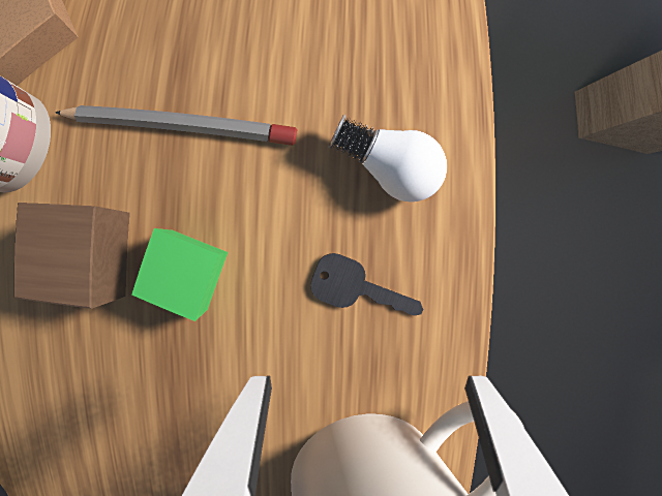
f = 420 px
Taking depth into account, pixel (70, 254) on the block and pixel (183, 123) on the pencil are 77 mm apart.
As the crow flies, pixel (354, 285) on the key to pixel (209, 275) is 67 mm.
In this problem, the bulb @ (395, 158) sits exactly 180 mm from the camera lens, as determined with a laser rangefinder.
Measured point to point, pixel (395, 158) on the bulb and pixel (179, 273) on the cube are 107 mm apart.
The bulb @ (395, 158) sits 180 mm from the camera.
